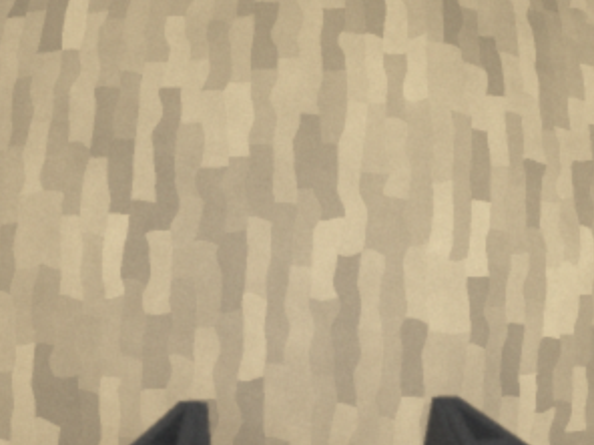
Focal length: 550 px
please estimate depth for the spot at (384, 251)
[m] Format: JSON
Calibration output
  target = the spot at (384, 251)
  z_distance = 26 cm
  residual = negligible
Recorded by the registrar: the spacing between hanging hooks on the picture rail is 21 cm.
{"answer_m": 0.26}
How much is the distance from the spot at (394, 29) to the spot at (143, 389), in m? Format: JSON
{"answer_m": 0.22}
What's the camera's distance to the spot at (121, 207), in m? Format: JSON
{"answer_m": 0.249}
